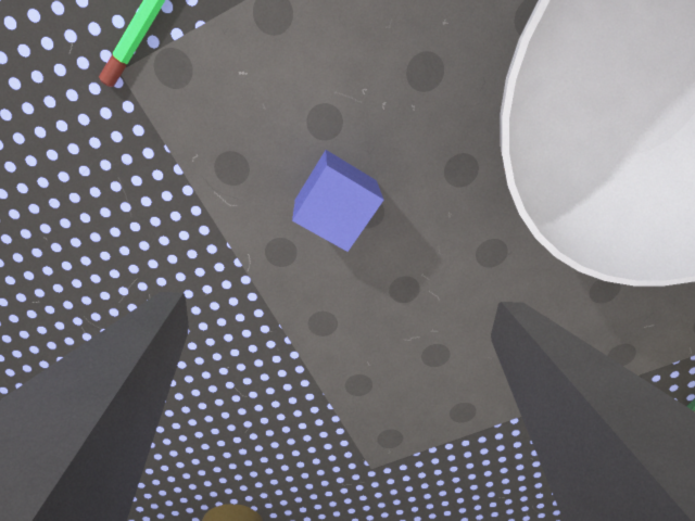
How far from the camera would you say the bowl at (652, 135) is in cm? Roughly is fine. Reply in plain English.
26 cm or so.
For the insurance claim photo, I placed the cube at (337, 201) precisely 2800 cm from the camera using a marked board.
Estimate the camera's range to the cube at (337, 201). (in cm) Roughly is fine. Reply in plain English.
2800 cm can't be right. It looks like about 23 cm.
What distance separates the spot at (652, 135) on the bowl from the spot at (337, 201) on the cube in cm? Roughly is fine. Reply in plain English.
Estimated: 17 cm.
